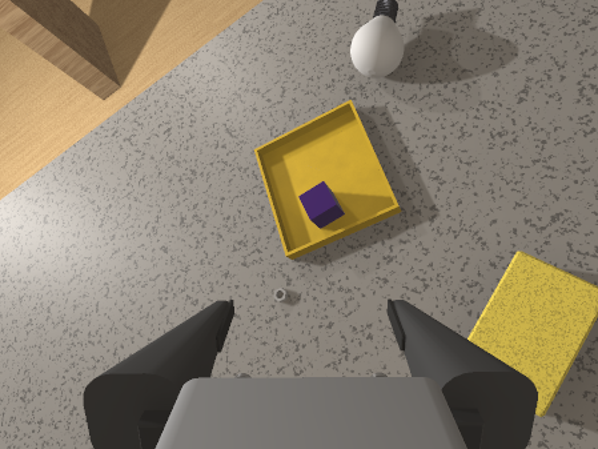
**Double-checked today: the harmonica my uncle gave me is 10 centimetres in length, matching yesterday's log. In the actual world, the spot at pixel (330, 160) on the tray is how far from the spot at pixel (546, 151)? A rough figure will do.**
21 centimetres

